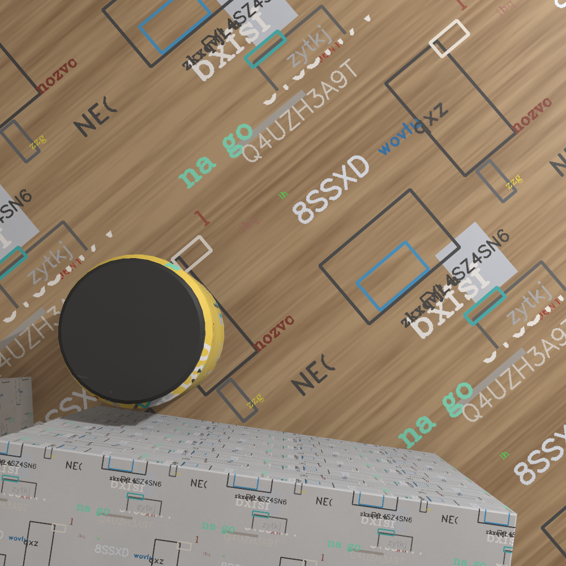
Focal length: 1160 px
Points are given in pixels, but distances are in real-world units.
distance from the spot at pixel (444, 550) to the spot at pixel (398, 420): 0.279 m
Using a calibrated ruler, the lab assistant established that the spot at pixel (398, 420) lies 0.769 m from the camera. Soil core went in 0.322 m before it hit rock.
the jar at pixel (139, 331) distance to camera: 0.623 m
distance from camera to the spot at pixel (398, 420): 0.769 m
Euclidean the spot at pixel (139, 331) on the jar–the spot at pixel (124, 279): 0.029 m
